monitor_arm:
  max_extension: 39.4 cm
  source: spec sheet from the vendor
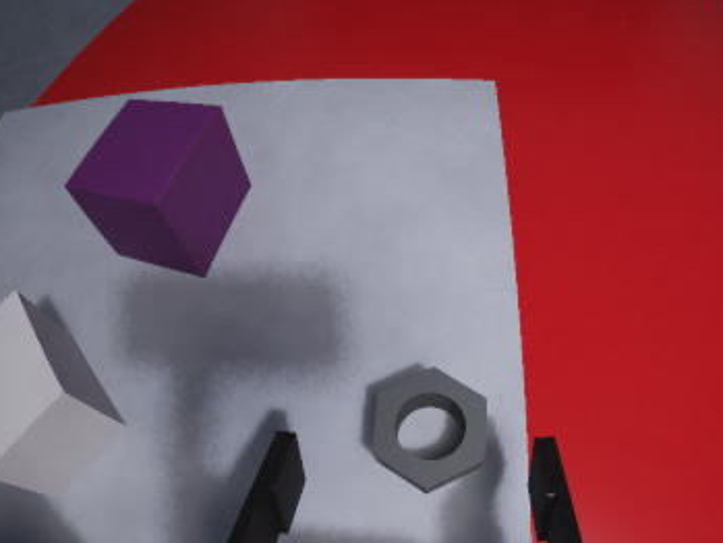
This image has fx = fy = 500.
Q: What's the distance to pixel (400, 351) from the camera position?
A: about 20.2 cm
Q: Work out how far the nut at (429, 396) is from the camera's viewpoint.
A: about 17.5 cm
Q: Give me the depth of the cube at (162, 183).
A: about 18.6 cm
